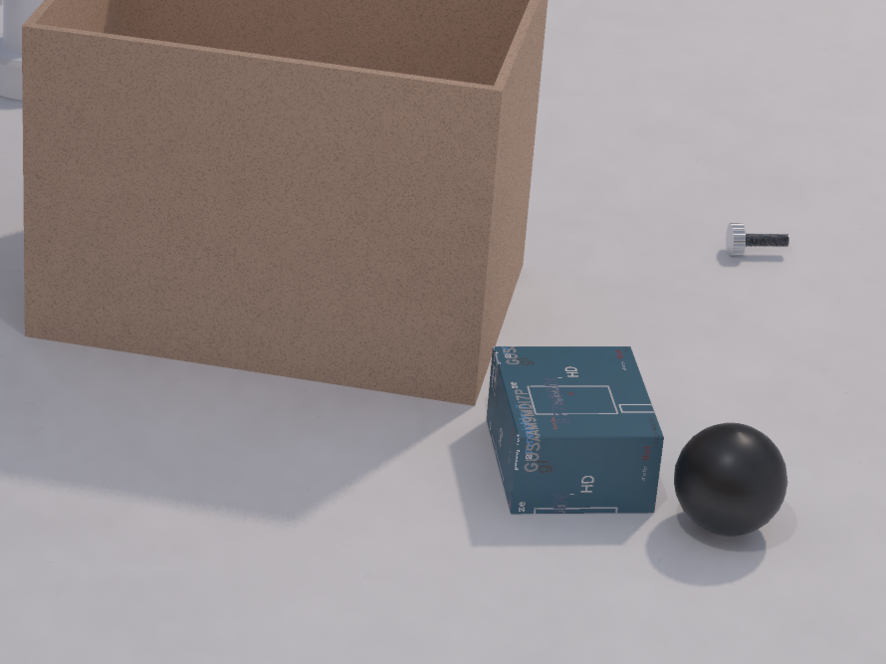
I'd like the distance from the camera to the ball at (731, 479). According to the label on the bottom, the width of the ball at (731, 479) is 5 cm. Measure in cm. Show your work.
True span: about 5.0 cm (from the question)
Opposite edges: (690, 439), (770, 519)
Apparent span = sqrt((770 - 690)^2 + (519 - 439)^2) = 113 px
Focal length: about 2590 px
Depth = focal length * true span / apparent span = 2590 * 5.0 / 113 = 114.6 cm
